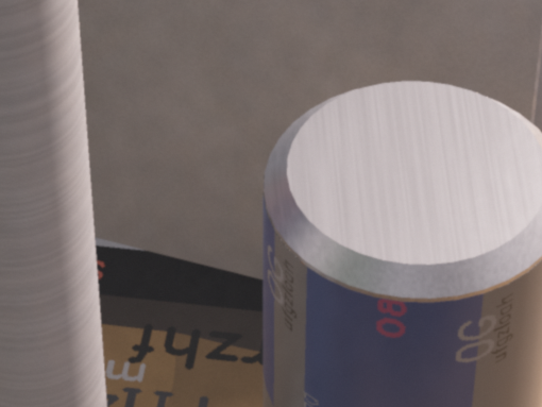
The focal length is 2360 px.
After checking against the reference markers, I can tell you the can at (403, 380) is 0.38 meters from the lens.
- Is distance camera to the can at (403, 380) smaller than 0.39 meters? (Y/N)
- Y.
